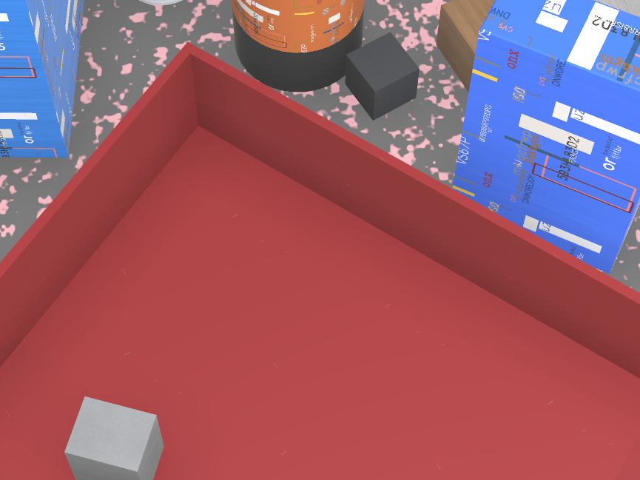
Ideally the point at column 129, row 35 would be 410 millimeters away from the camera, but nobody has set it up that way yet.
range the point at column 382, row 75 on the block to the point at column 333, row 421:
201 millimeters
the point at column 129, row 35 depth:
896 millimeters
